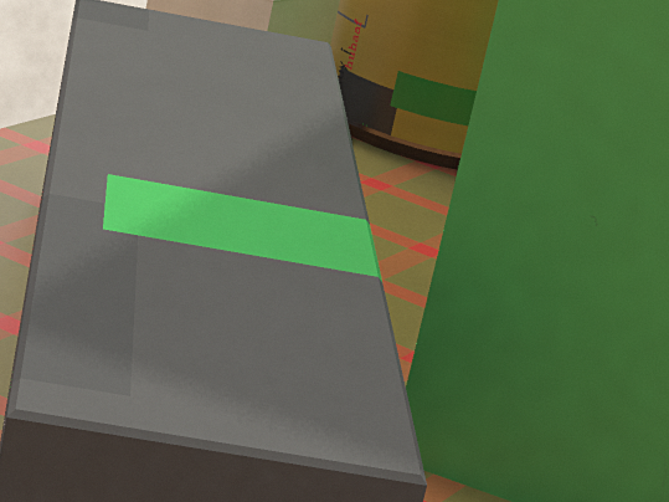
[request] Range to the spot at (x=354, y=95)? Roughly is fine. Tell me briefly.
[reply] 50 centimetres, roughly.
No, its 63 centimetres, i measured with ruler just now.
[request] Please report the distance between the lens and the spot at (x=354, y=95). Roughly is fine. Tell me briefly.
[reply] 63 centimetres, as you mentioned.
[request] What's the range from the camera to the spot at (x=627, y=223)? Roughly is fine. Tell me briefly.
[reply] Depth: 42 centimetres.
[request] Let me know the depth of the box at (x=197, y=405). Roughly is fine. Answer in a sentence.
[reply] That's 33 centimetres.
